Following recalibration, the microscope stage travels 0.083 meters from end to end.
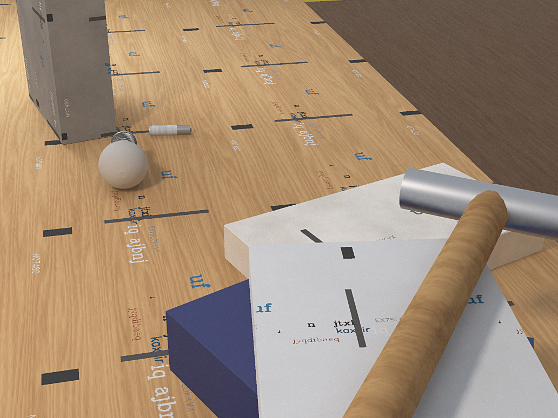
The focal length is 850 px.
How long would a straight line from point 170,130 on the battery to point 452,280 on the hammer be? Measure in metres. roughly 0.558 meters
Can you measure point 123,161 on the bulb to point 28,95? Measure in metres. roughly 0.315 meters
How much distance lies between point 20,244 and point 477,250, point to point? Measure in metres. roughly 0.42 meters
